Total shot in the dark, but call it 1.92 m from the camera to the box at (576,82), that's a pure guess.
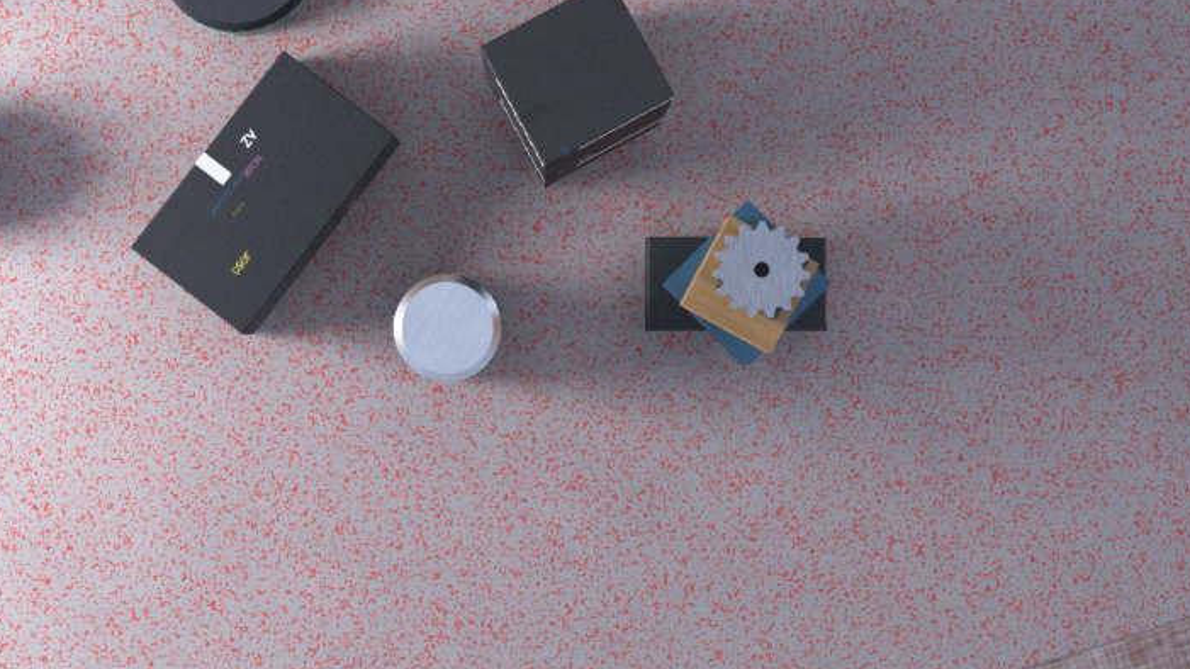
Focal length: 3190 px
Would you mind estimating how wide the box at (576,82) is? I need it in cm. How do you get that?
Depth ≈ 150.3 cm
Endpoints: (507, 119), (646, 44)
Apparent size = √((646 - 507)² + (119 - 44)²) = 158 px
Actual size = depth · apparent size / focal length = 150.3 · 158 / 3190 = 7.4 cm
